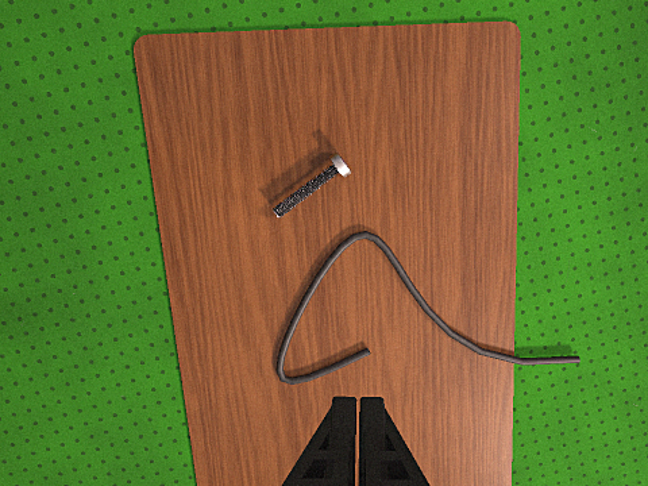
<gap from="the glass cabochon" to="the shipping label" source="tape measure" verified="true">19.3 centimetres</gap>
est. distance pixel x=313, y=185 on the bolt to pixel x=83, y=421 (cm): 21.9
